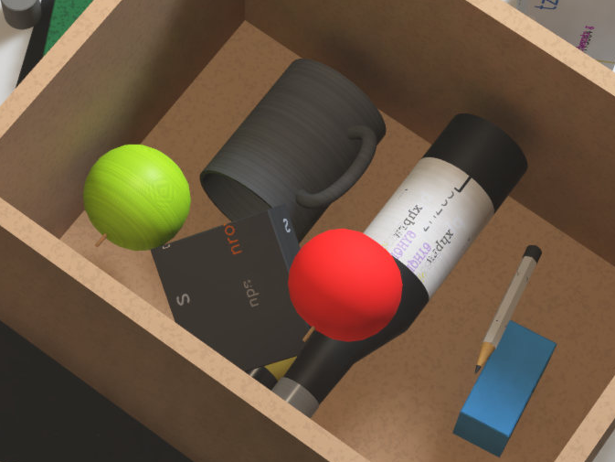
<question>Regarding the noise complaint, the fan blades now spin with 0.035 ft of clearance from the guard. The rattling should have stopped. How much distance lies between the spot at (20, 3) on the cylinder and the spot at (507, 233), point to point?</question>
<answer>Approximately 1.3 ft</answer>
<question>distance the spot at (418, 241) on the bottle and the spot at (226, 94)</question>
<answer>Approximately 0.8 ft</answer>
